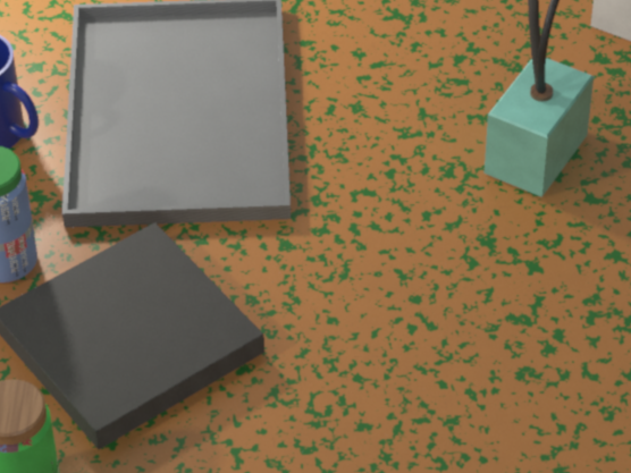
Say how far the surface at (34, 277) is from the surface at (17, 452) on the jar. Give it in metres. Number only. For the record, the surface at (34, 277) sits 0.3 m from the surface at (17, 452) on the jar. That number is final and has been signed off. 0.3
